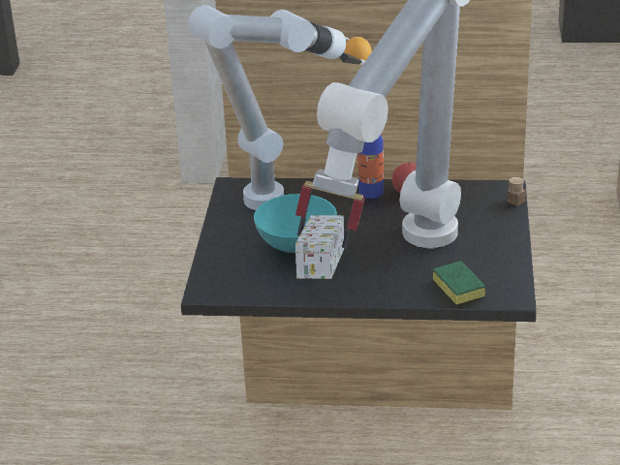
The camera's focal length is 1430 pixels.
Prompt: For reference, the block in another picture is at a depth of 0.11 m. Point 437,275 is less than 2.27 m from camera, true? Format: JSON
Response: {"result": false}

